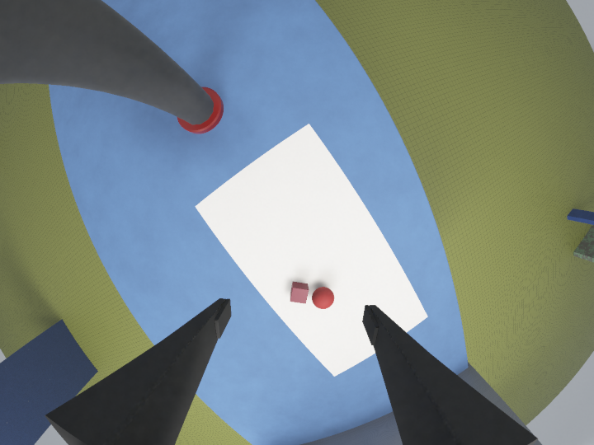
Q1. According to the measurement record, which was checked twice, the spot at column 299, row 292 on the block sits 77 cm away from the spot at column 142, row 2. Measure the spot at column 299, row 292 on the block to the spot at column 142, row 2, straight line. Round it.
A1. 77 cm

